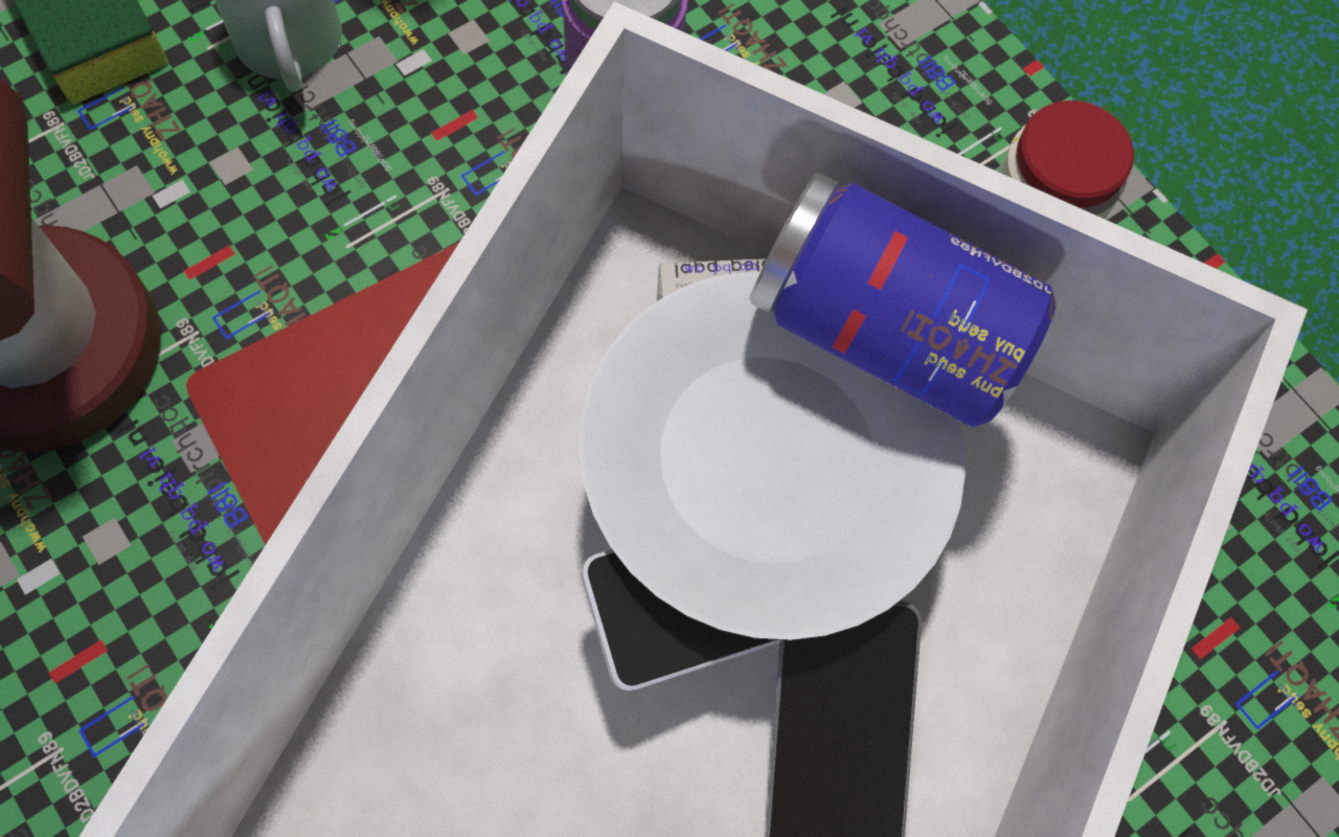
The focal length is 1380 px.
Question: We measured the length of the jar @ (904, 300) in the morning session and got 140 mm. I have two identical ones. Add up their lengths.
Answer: 280 mm

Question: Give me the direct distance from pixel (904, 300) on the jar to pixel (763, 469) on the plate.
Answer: 127 mm

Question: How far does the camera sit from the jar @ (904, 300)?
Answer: 686 mm

